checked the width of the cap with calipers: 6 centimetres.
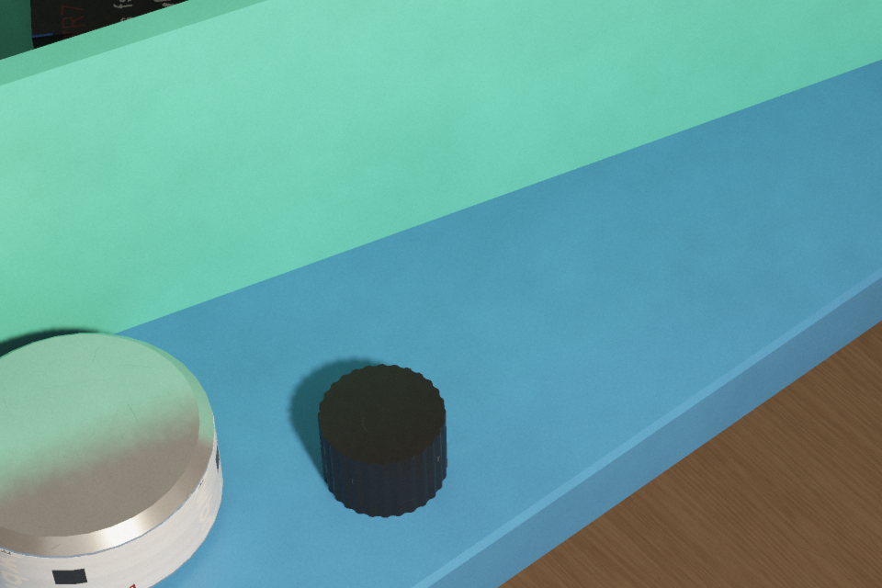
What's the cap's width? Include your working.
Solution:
True size = 6.0 cm (your figure)
Answer: 6.0 cm
